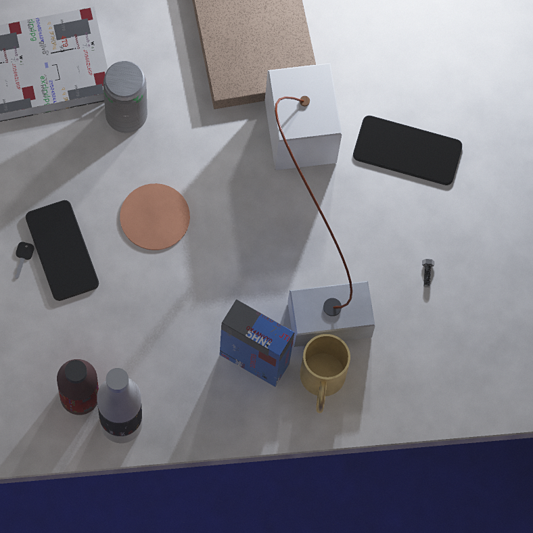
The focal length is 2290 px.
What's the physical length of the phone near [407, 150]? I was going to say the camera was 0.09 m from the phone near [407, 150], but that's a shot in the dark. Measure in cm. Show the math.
Distance ≈ 336.3 cm
Edges: (358, 136), (457, 164)
Apparent size = √((457 - 358)² + (164 - 136)²) = 103 px
Physical size = distance × apparent size / focal length = 336.3 × 103 / 2290 = 15.1 cm
